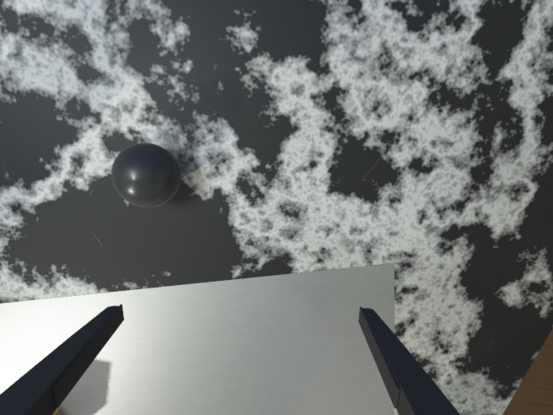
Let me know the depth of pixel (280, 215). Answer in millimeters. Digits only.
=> 227
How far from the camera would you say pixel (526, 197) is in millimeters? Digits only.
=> 225
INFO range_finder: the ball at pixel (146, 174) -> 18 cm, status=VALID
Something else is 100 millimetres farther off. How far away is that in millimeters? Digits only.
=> 280
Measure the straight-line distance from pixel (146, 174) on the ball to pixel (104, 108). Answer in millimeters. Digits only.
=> 65
